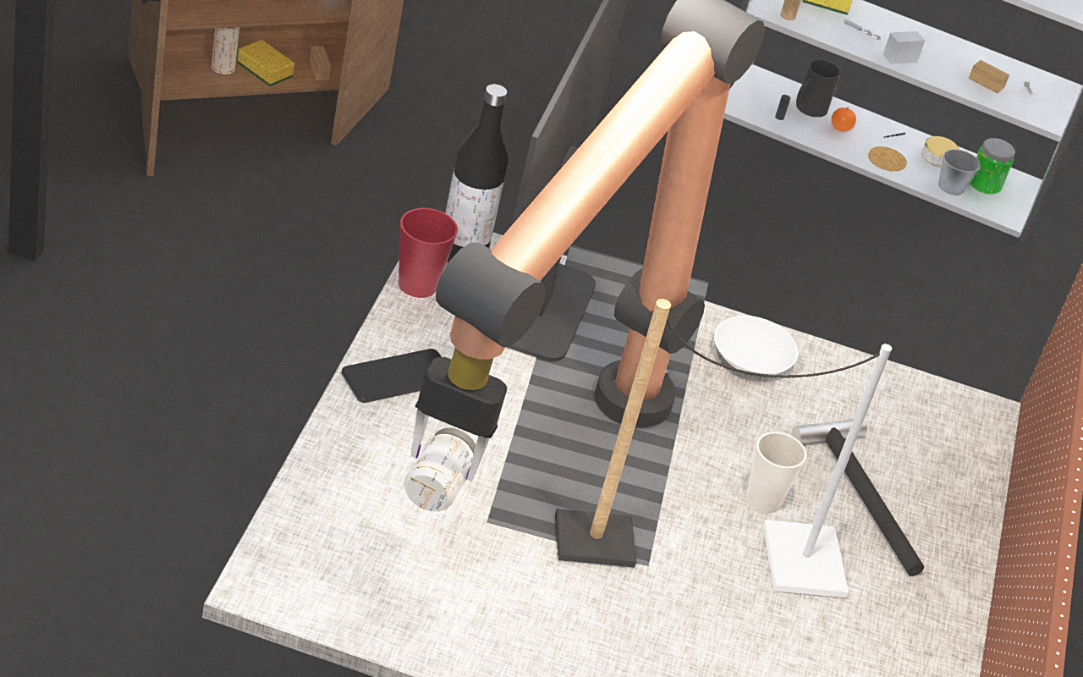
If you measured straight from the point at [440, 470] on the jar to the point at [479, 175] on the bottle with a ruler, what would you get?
0.68 meters

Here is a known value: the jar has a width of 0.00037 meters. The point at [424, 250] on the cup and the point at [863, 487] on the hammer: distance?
0.71 meters

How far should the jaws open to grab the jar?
I think there's been a mix-up: it looks like 0.06 meters, not 0.00037 meters.

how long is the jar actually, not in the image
0.11 meters

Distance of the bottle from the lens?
3.08 meters

